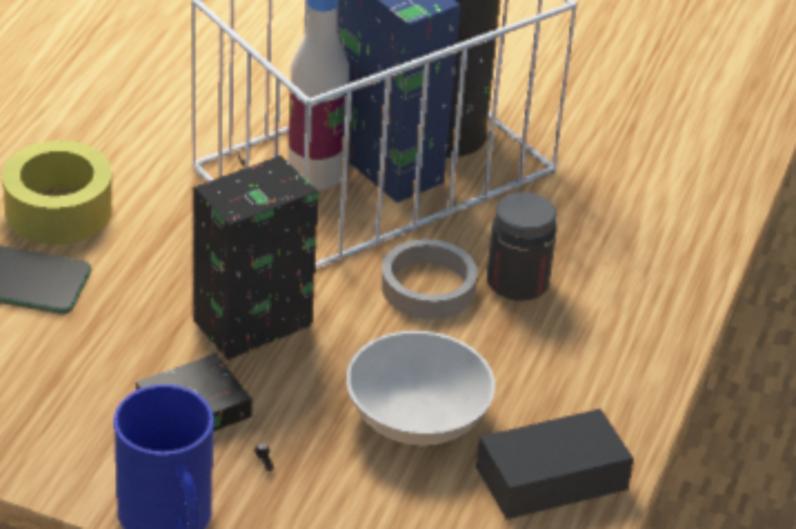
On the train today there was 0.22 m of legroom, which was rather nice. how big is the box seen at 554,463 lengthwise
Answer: ~0.13 m
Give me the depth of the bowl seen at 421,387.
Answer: ~2 m
